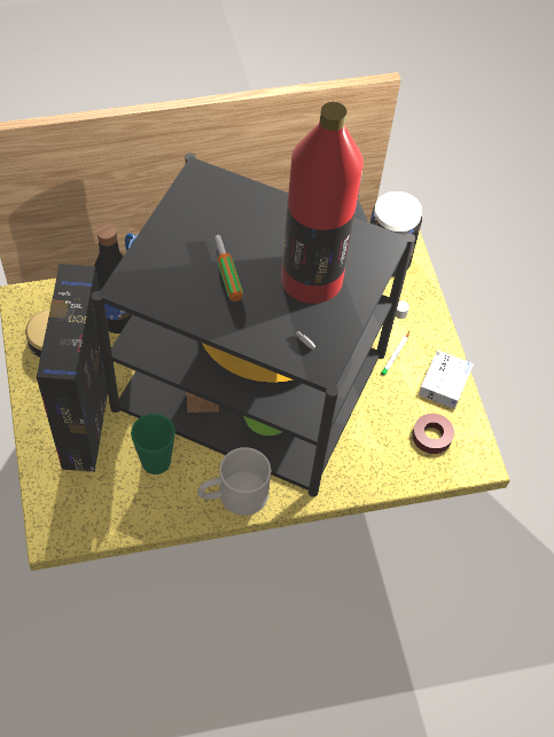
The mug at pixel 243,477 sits 5.4 feet from the camera.
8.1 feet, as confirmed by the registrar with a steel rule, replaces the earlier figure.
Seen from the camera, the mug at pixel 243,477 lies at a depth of 8.1 feet.
